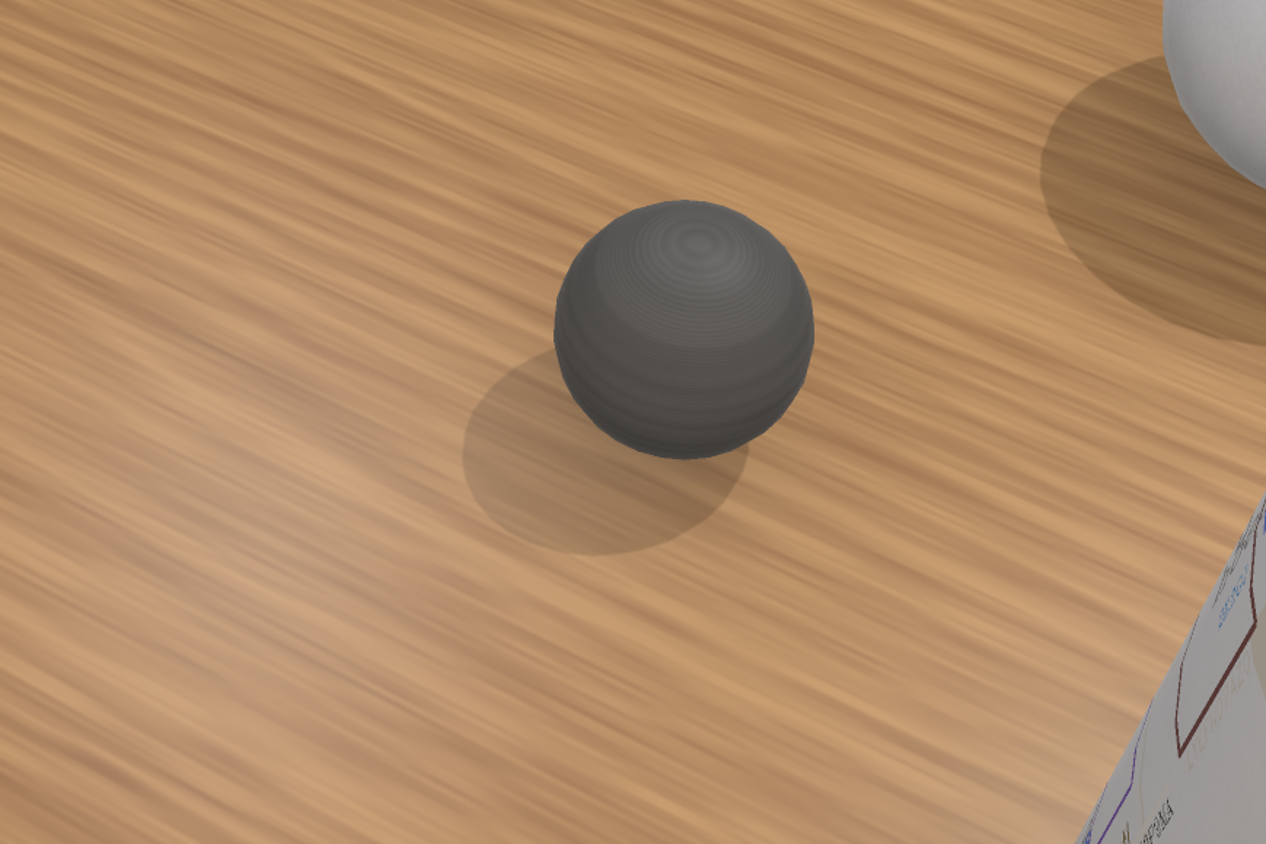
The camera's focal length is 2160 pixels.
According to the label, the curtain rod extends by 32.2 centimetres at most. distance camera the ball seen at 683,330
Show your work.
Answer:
Physical span: about 3.9 cm
Opposite edges: (592, 421), (776, 237)
Span in the image = sqrt((776 - 592)^2 + (421 - 237)^2) = 260 px
Depth = focal length * physical span / span in the image = 2160 * 3.9 / 260 = 32.4 cm
